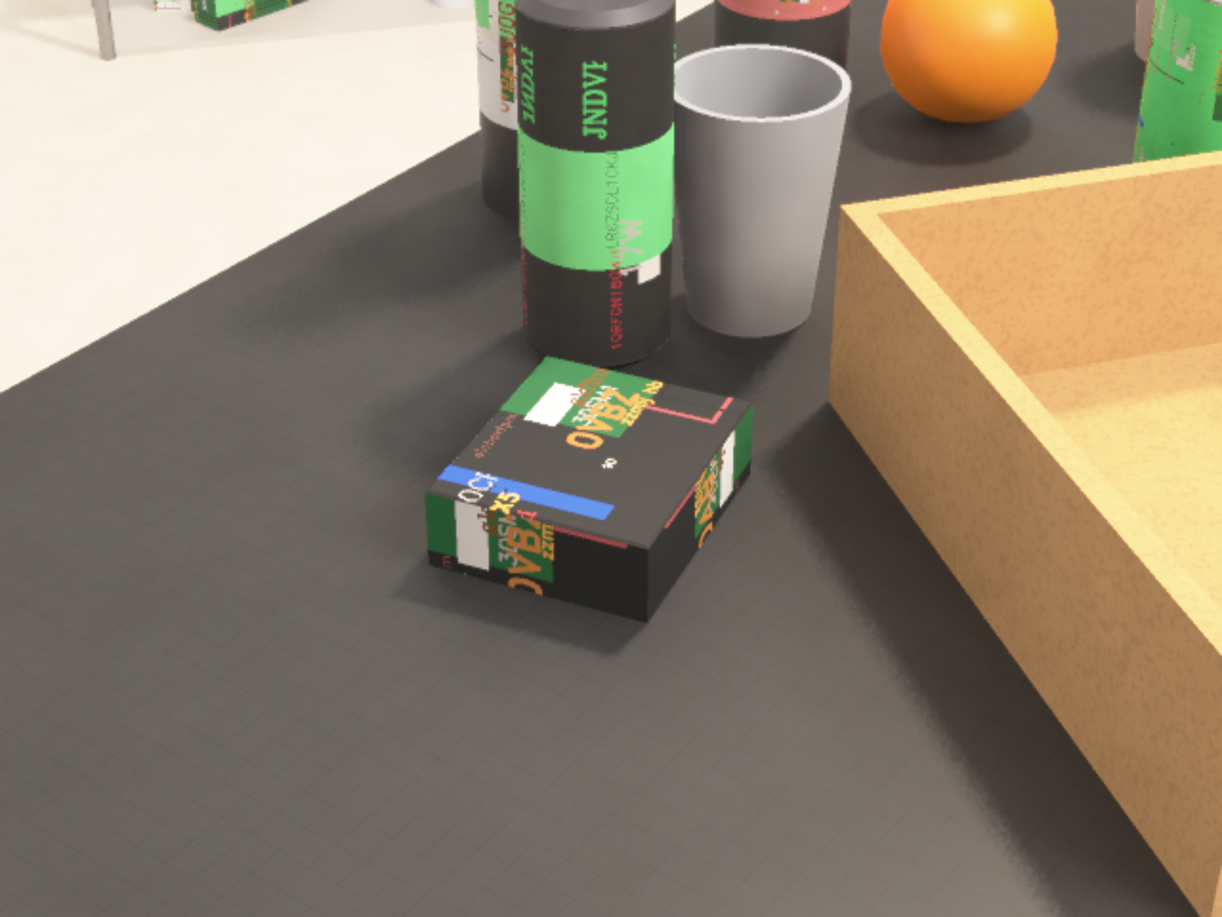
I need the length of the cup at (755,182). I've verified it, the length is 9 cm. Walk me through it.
Actual size: about 9.0 cm (given)
Answer: 9.0 cm
